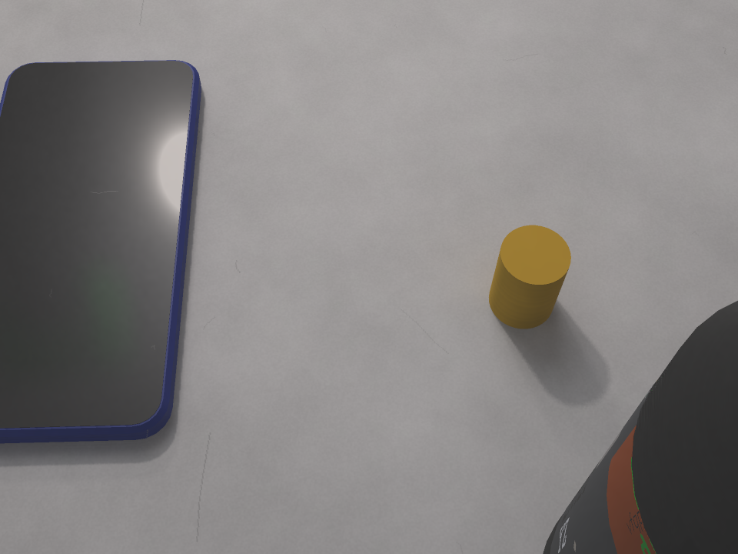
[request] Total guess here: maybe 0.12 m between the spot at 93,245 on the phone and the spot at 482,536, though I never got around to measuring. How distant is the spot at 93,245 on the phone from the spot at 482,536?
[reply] I'd say 0.147 m.
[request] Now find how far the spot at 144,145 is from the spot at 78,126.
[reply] Estimated: 0.025 m.
